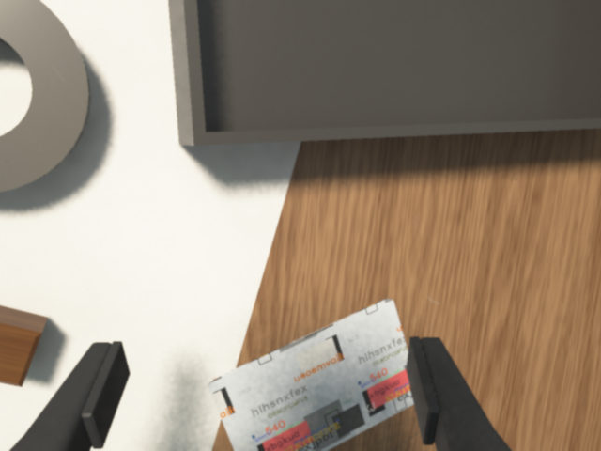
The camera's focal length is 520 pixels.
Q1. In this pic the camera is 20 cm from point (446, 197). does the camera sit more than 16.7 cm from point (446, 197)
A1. Yes

